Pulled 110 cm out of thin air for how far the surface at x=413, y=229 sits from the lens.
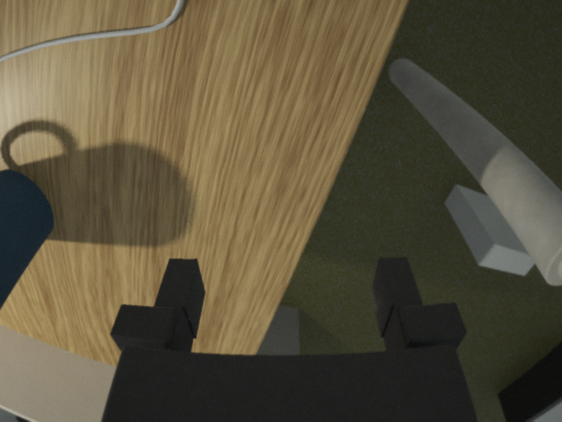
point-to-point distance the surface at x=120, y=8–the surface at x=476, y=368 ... 273 cm
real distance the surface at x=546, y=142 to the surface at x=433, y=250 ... 66 cm
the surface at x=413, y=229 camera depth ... 134 cm
